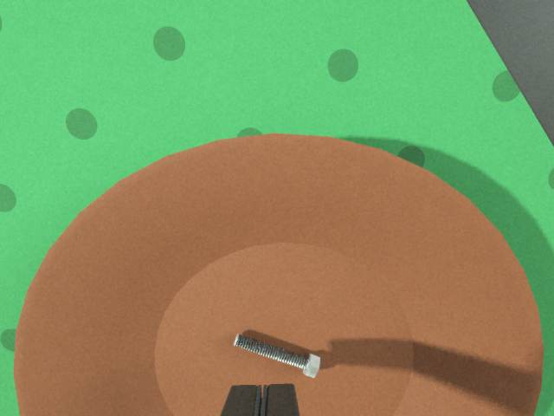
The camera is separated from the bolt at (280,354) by 132 millimetres.
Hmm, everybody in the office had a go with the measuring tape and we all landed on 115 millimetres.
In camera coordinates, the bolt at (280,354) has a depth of 115 millimetres.
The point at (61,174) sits 111 millimetres from the camera.
